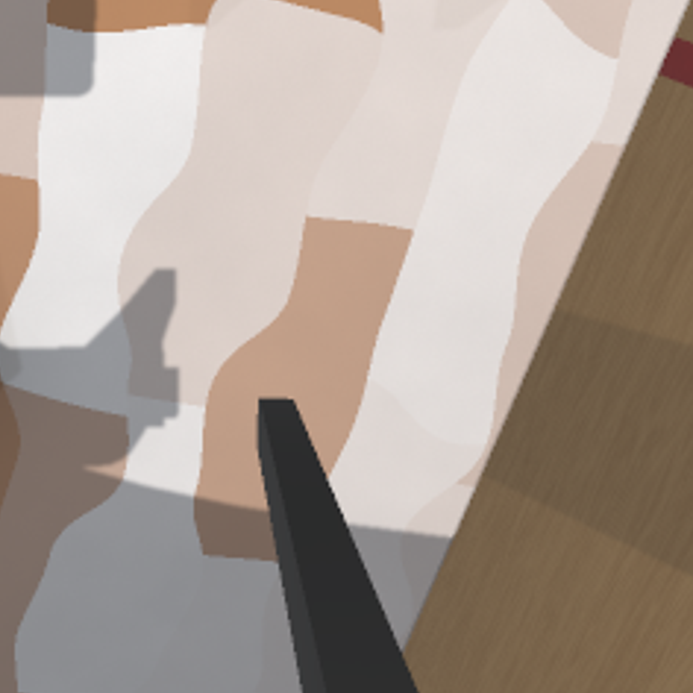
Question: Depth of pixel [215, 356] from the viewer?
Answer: Roughly 10.7 in.

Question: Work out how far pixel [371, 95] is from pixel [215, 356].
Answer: About 3.4 in.

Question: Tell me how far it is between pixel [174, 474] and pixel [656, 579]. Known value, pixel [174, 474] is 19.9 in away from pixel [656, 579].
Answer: That's given as 19.9 in.

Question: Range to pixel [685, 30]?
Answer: 30.3 in from the camera.

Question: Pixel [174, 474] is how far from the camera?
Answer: That's 11.3 in.

